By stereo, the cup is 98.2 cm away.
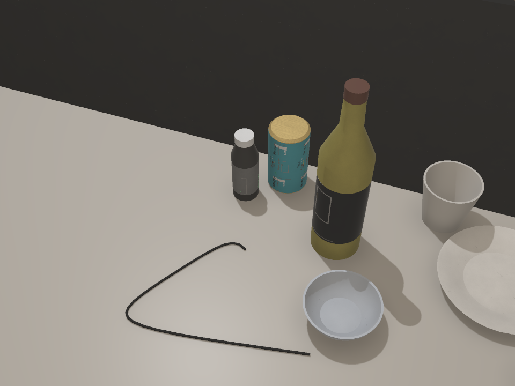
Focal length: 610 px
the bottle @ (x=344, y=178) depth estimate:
80.2 cm
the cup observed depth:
98.2 cm
